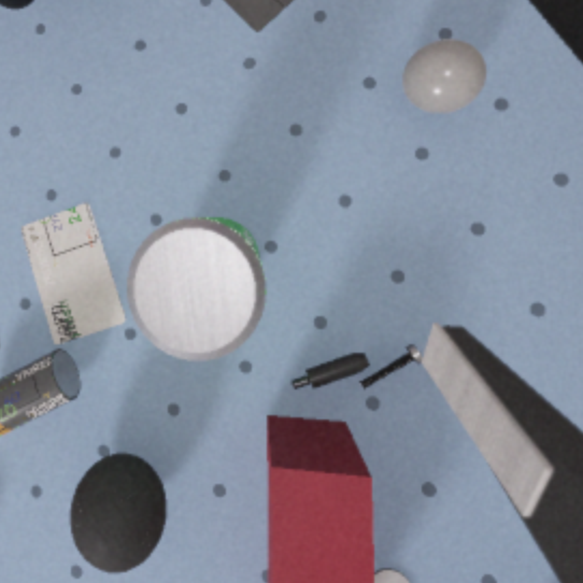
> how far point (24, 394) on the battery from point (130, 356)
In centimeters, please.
Roughly 6.9 cm in a straight line.
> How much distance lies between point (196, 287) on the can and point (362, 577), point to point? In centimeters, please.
It's about 17.7 cm.
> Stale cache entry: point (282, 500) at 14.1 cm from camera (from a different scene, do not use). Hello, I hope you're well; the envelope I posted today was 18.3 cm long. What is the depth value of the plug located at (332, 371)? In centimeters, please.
It's about 30.4 cm away.
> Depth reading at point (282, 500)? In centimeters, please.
Approximately 26.1 cm.
